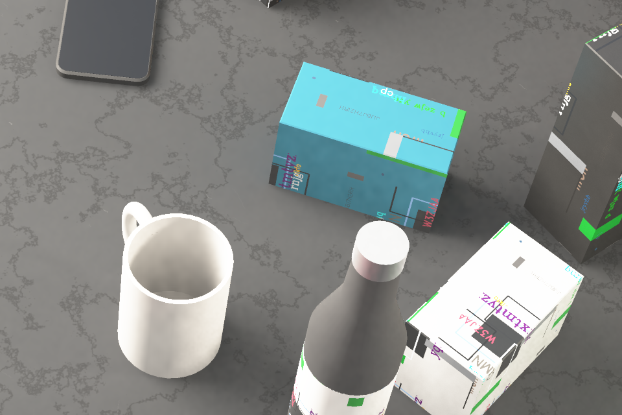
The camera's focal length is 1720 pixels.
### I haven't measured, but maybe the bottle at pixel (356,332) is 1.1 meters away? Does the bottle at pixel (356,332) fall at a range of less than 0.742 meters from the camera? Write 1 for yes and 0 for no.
0

